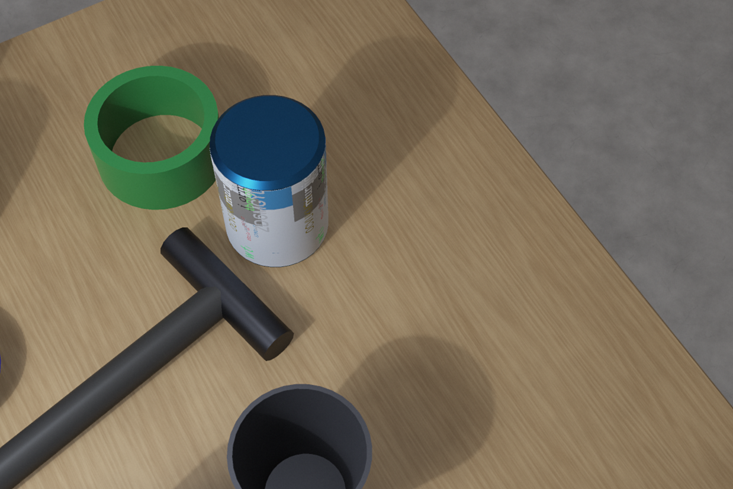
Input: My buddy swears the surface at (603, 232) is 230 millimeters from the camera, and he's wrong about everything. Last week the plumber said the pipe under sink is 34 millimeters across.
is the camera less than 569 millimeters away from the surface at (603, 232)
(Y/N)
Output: N
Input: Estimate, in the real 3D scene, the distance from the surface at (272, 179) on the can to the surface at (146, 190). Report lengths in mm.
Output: 134
